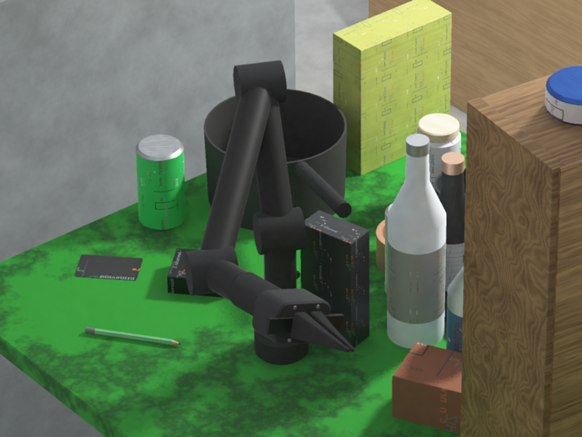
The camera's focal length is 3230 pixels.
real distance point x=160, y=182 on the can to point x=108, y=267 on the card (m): 0.14
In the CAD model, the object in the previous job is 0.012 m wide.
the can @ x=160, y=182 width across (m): 0.07
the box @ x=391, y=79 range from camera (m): 4.57
